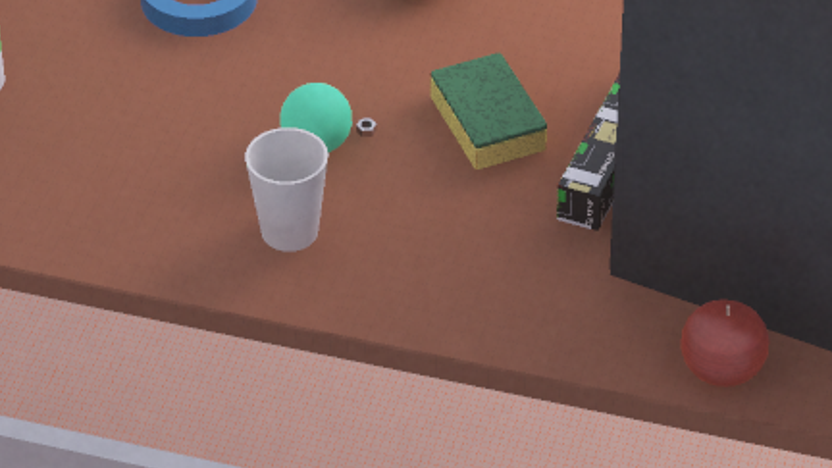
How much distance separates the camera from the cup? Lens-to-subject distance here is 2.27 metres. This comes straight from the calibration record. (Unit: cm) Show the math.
Distance from the camera ≈ 227.0 cm (your figure)
No estimate is needed, so the answer is 227.0 cm.
